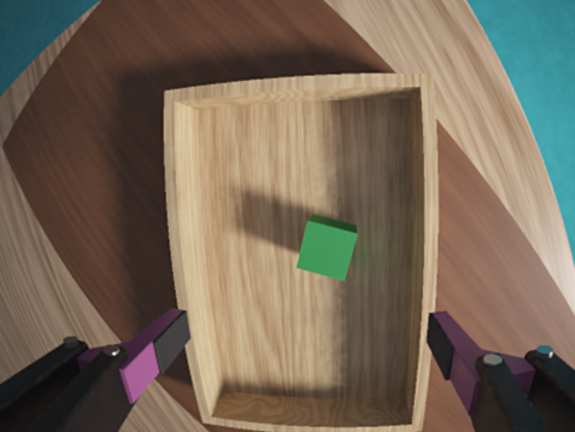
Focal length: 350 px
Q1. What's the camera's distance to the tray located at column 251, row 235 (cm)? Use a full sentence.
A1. The tray located at column 251, row 235 is at a depth of 21 cm.

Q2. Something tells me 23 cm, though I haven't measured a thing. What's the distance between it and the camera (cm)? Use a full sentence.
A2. The z-distance from the camera to the tray located at column 251, row 235 is 21 cm.

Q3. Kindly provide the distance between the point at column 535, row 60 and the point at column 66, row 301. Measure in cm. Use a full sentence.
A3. Measured in 3D, the distance from the point at column 535, row 60 to the point at column 66, row 301 is 144 cm.

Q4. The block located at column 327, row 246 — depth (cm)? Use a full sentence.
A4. The range from the camera to the block located at column 327, row 246 is 18 cm.

